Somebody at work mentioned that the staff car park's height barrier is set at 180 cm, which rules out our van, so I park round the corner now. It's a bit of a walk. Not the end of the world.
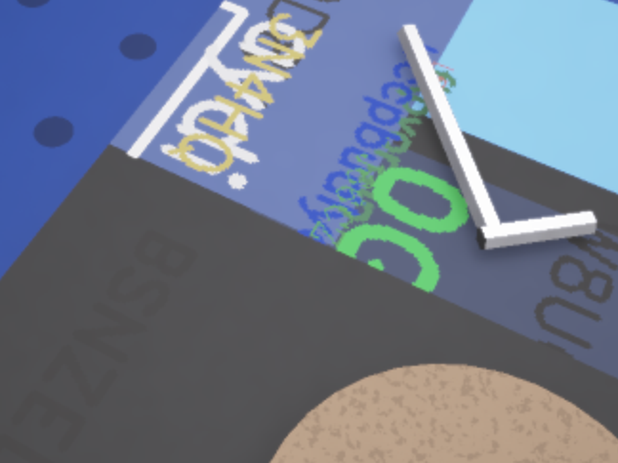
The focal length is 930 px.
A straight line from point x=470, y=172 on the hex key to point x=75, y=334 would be 12.4 cm long.
